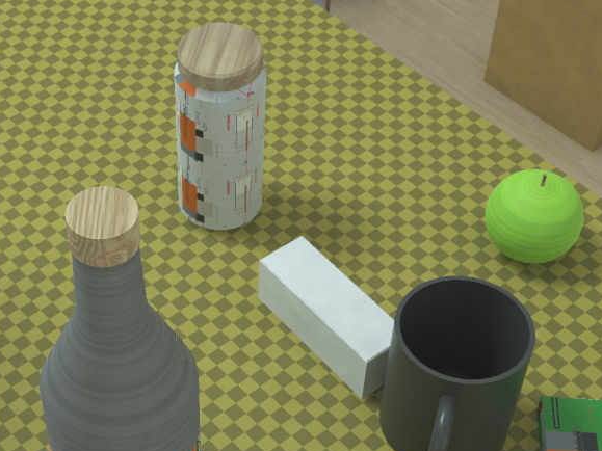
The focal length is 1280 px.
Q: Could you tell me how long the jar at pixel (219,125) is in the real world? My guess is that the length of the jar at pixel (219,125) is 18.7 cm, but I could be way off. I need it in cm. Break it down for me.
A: Distance ≈ 87.4 cm
Endpoints: (219, 23), (219, 229)
Span in pixels = 229 − 23 = 206 px
Real span = distance × span in pixels / focal length = 87.4 × 206 / 1280 = 14.1 cm
